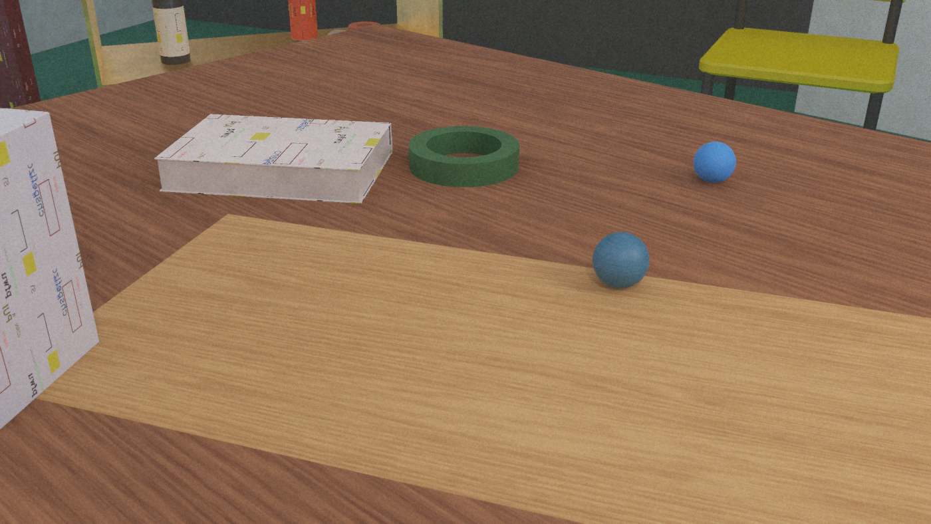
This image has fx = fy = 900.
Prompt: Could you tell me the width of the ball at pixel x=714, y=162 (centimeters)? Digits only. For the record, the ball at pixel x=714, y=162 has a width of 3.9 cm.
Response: 3.9

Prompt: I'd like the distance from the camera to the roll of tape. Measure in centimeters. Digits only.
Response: 86.3

